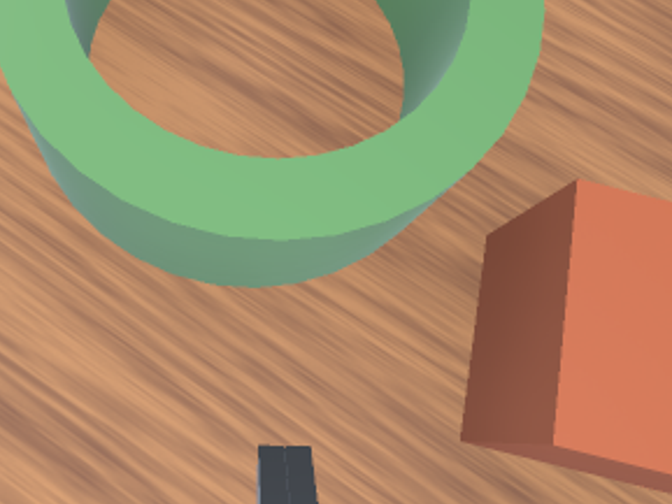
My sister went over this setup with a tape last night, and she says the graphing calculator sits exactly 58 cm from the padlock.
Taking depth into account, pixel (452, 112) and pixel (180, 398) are 8.1 cm apart.
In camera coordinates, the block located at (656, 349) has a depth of 14.6 cm.
